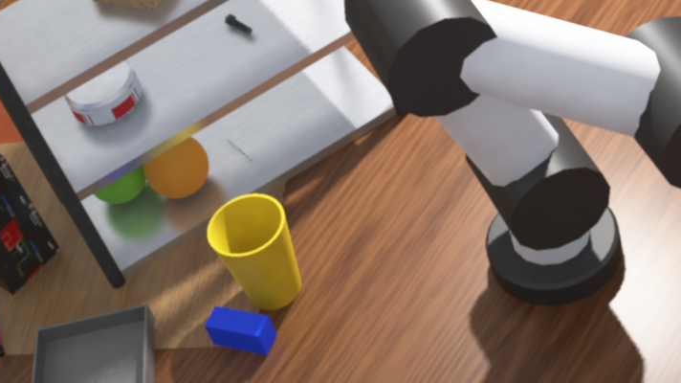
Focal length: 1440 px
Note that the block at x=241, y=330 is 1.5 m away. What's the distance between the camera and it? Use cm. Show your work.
Depth = 150.0 cm (your figure)
Answer: 150.0 cm
